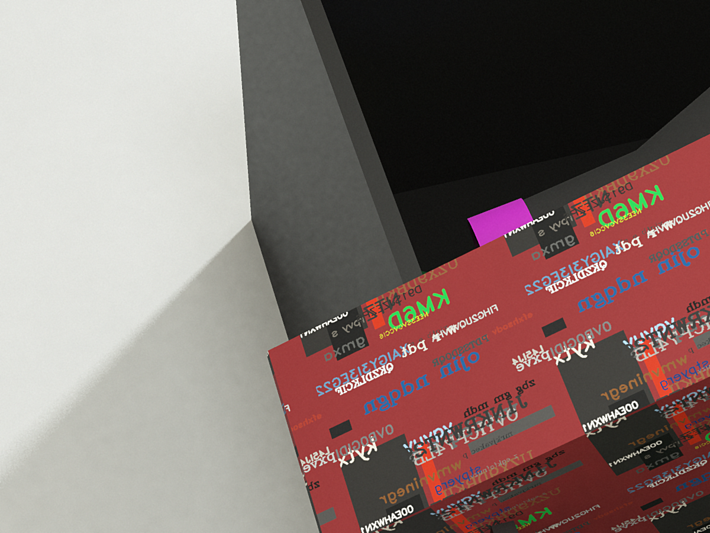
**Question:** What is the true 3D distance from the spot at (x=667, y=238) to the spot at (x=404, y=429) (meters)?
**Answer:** The 3D distance between the spot at (x=667, y=238) and the spot at (x=404, y=429) comes to 0.07 m.

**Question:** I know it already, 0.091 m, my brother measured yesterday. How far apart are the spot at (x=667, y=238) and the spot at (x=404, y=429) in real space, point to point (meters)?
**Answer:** Between the spot at (x=667, y=238) and the spot at (x=404, y=429), the distance is 0.091 m.

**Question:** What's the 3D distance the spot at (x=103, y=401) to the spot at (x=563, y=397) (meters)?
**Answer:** A straight line from the spot at (x=103, y=401) to the spot at (x=563, y=397) would be 0.419 m long.

